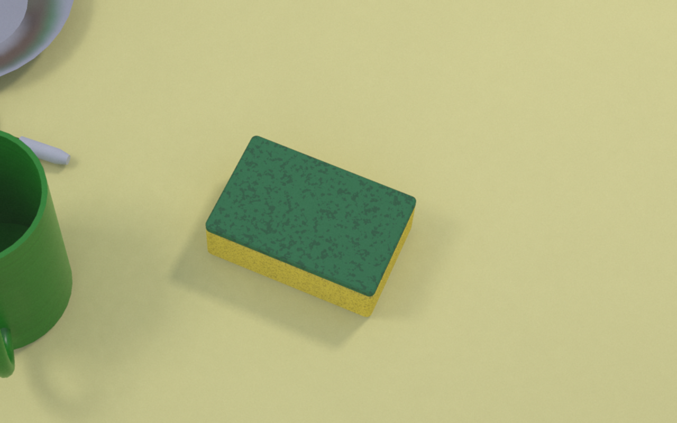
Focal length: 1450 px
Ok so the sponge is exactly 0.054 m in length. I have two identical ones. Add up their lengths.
0.108 m
